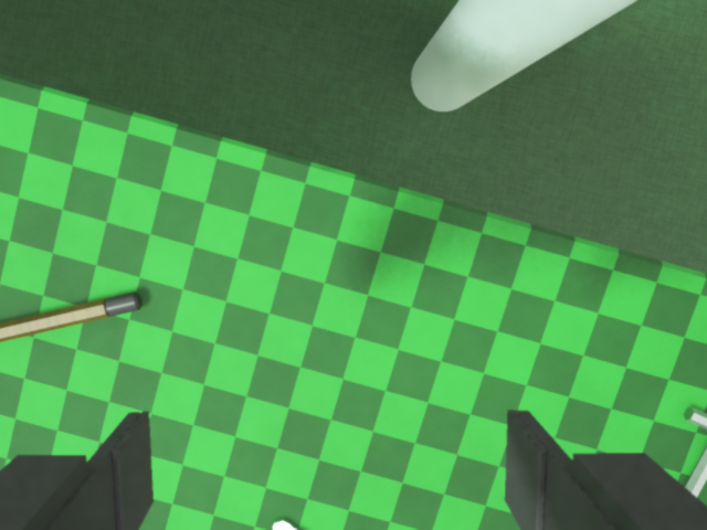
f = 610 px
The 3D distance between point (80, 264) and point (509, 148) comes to 28.1 in.
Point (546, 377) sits 10.5 in from the camera.
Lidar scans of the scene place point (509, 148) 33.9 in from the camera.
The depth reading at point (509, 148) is 33.9 in.
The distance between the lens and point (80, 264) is 9.9 in.
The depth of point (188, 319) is 10.1 in.
